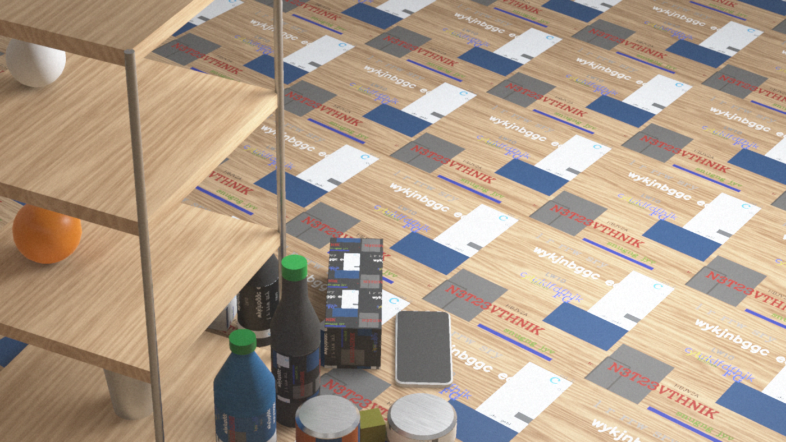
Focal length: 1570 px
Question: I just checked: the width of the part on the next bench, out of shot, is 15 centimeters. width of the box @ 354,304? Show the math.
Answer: Depth ≈ 202.8 cm
Endpoints: (326, 302), (381, 303)
Size in pixels = √((381 - 326)² + (303 - 302)²) = 55 px
True size = depth · size in pixels / focal length = 202.8 · 55 / 1570 = 7.1 cm
